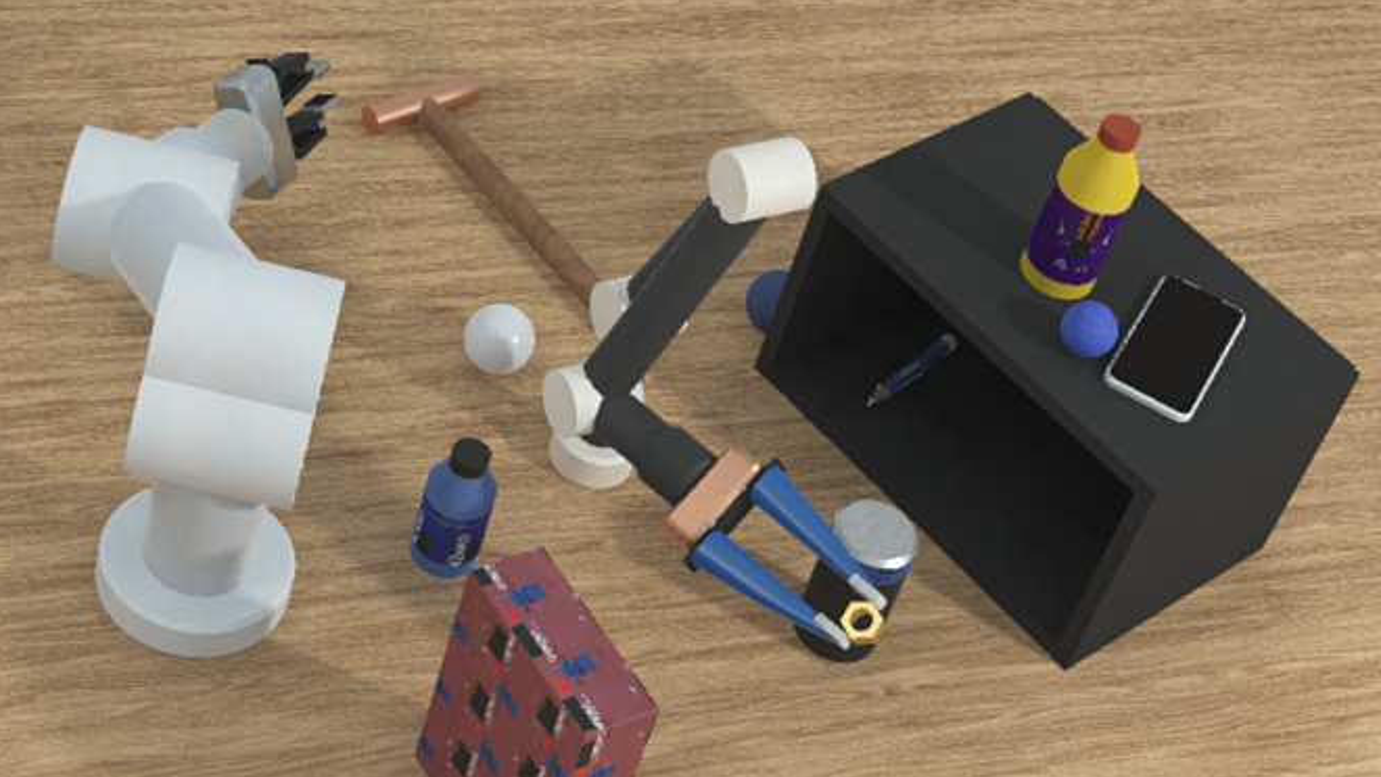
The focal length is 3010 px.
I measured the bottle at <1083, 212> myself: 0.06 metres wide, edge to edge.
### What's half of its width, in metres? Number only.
0.03

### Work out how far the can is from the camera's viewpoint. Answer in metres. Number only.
2.29

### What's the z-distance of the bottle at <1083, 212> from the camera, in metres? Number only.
2.36

